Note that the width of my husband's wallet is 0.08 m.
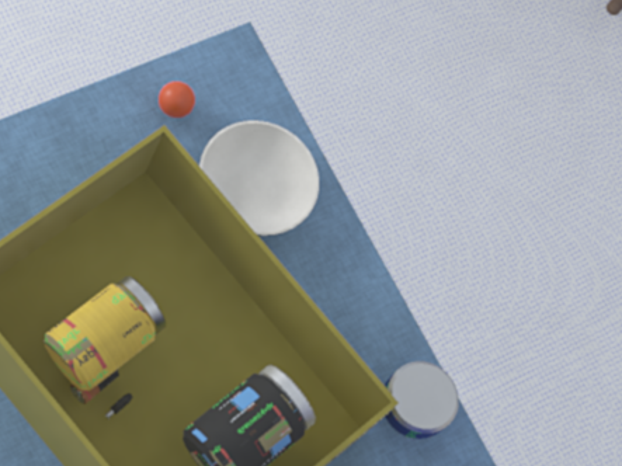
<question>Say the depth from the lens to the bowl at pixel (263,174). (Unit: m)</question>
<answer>2.25 m</answer>
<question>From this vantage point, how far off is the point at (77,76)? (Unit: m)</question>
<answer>3.19 m</answer>
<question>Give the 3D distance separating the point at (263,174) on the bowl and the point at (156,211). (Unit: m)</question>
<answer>0.14 m</answer>
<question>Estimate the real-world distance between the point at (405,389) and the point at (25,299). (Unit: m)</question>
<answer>0.44 m</answer>
